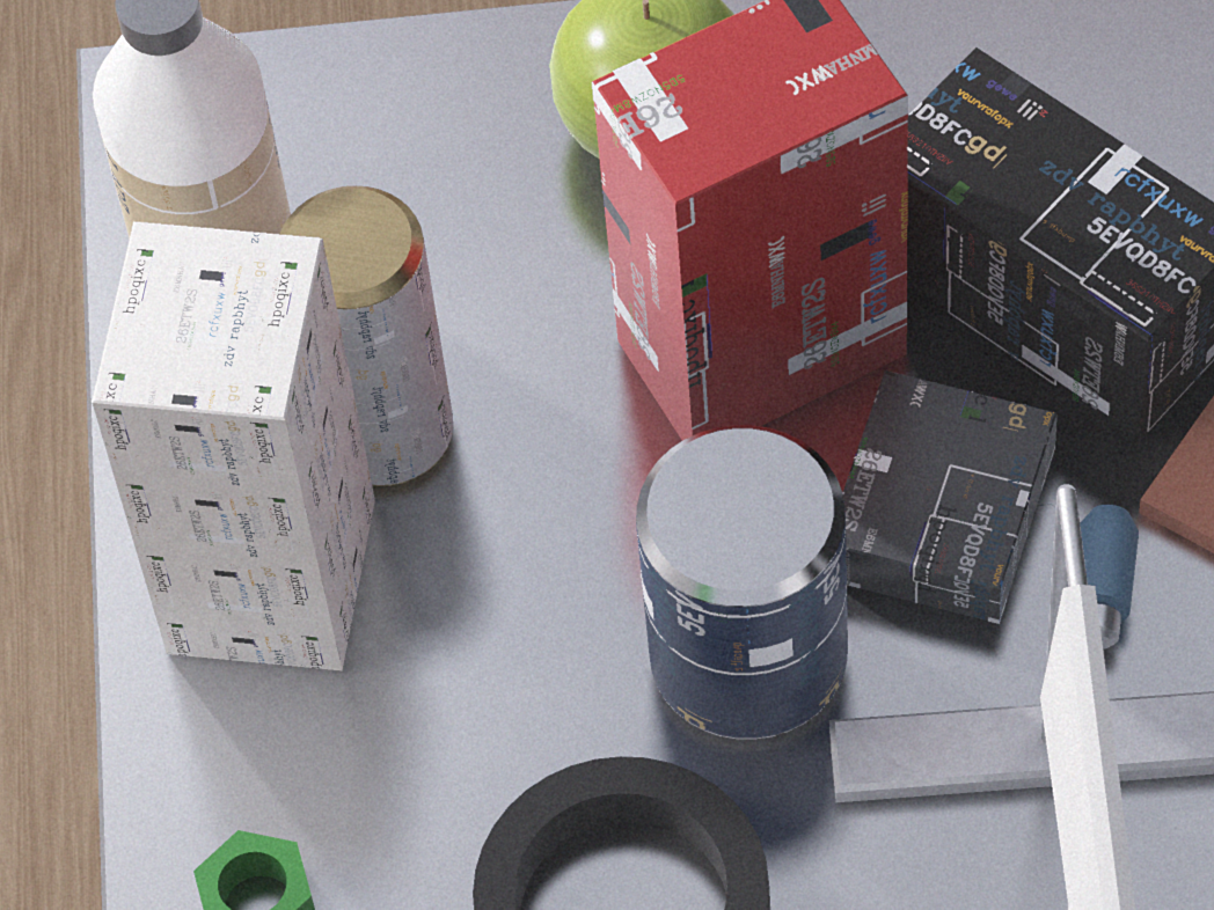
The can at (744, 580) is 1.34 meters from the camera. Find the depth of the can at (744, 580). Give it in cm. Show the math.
Distance from the camera ≈ 134.0 cm (your figure)
No estimate is needed, so the answer is 134.0 cm.
